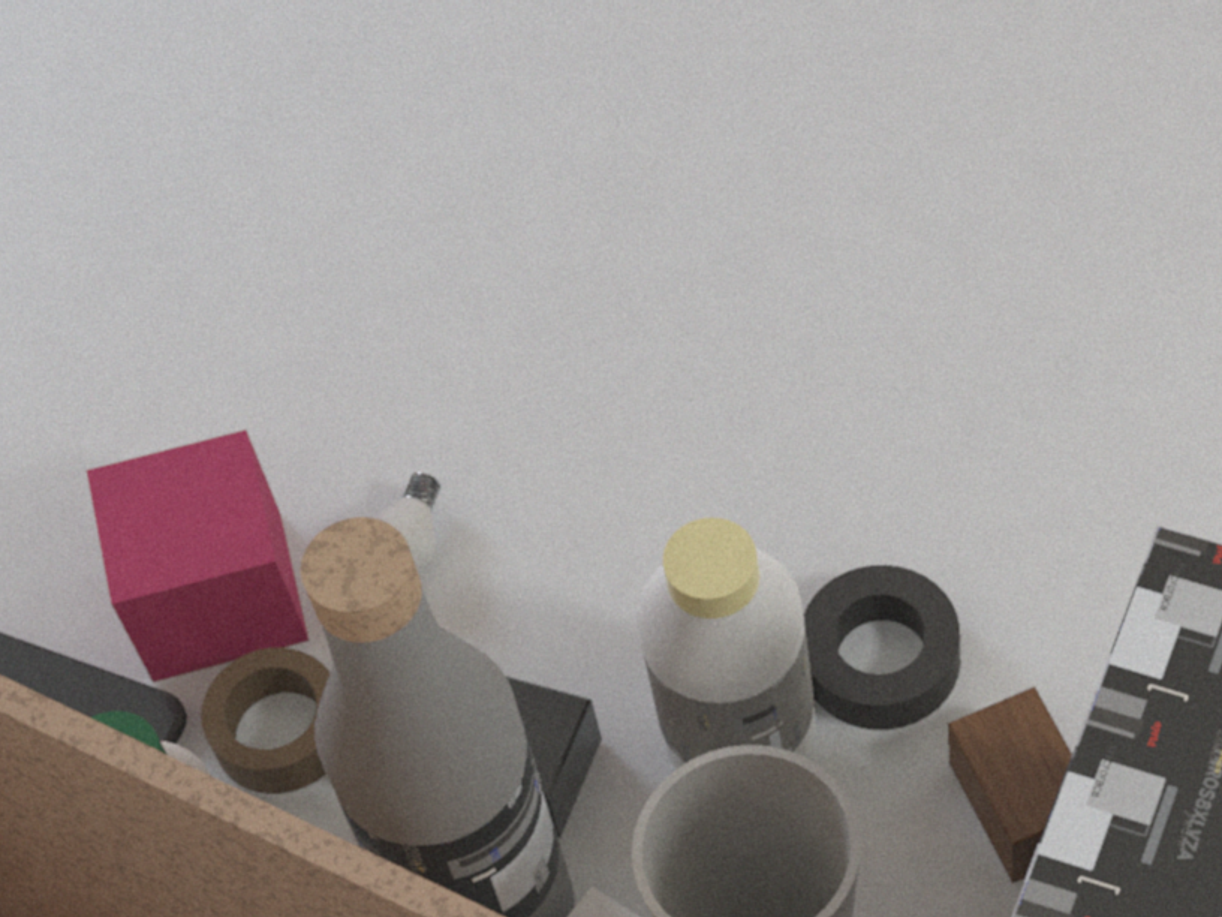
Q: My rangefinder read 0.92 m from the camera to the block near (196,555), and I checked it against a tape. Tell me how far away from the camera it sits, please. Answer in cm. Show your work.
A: Depth = 92.0 cm (as stated)
No estimate is needed, so the answer is 92.0 cm.
